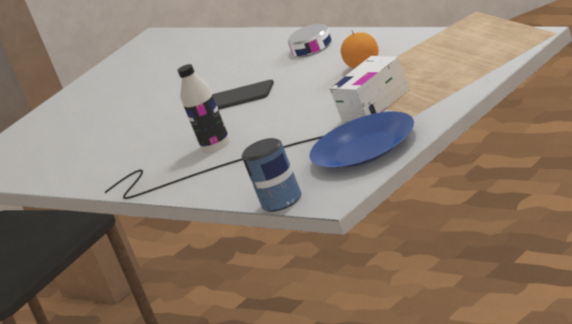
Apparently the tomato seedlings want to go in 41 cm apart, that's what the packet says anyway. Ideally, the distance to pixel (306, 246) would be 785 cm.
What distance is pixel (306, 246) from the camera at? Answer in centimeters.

594 cm

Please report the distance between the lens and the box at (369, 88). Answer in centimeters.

421 cm

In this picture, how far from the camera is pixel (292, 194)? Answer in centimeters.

400 cm

